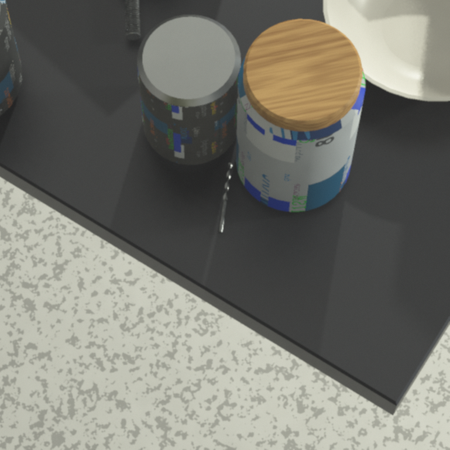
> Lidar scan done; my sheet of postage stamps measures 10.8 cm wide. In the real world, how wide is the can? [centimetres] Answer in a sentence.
The can measures 6.9 cm across.
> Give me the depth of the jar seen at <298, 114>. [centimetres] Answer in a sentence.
The distance between the lens and the jar seen at <298, 114> is 105.8 cm.
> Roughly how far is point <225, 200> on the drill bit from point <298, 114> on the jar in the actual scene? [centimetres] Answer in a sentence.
Measured in 3D, the distance from point <225, 200> on the drill bit to point <298, 114> on the jar is 15.9 cm.
